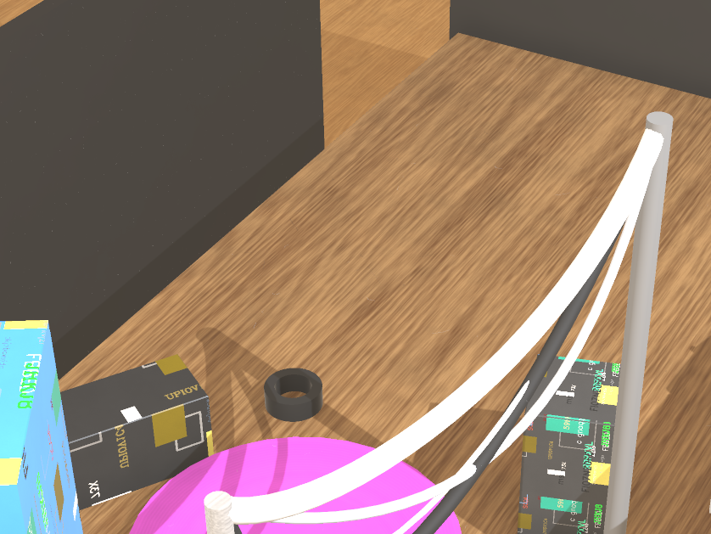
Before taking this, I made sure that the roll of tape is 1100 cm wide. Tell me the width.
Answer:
It looks closer to 4.9 cm, so I'd double-check that 1100 cm.
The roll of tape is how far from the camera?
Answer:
141.1 cm.
